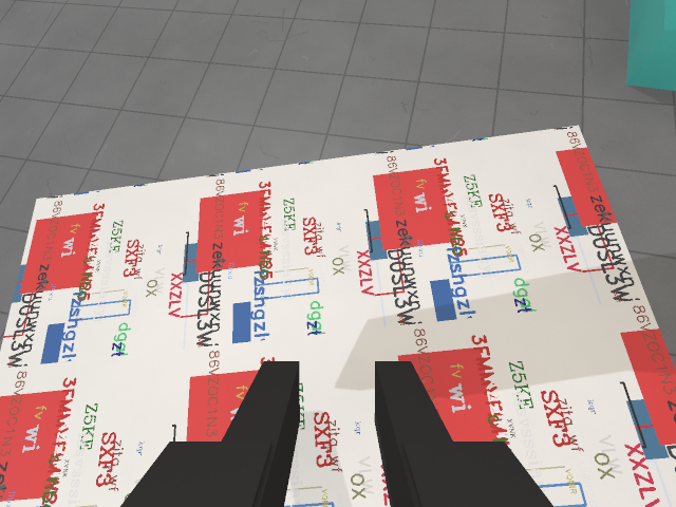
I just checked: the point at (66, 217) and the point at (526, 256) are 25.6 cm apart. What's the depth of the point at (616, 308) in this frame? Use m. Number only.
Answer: 0.191
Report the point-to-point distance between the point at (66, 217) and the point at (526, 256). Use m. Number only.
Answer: 0.256
